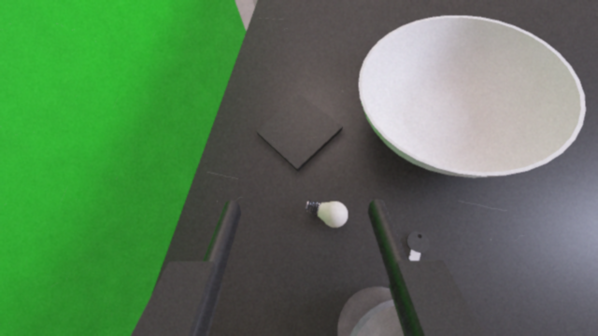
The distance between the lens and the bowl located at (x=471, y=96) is 28.9 cm.
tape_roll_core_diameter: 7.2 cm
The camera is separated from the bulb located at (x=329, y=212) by 23.6 cm.
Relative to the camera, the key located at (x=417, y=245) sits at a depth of 23.4 cm.
